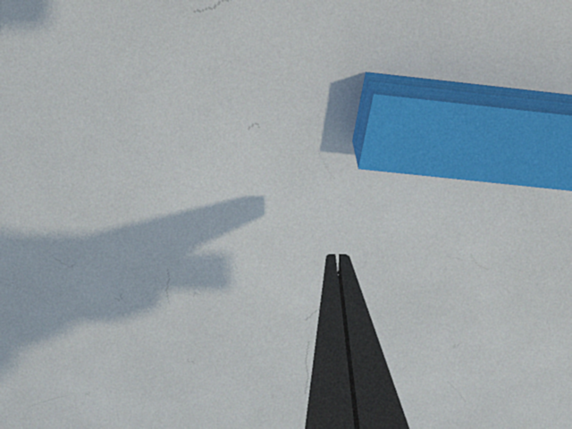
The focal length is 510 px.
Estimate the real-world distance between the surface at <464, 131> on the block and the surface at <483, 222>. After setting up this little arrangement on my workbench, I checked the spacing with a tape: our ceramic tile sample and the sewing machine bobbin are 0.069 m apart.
0.05 m
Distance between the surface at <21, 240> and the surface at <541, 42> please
0.181 m
